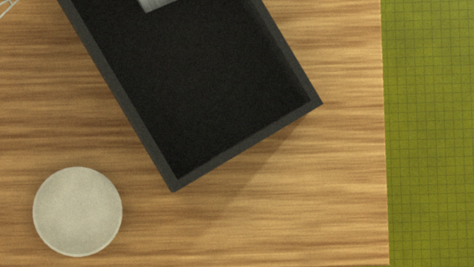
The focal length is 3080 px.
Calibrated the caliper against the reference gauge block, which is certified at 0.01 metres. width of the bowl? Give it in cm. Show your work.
Depth ≈ 369.8 cm
Edges: (32, 211), (122, 211)
Apparent span = 122 - 32 = 90 px
Physical span = depth · apparent span / focal length = 369.8 · 90 / 3080 = 10.8 cm
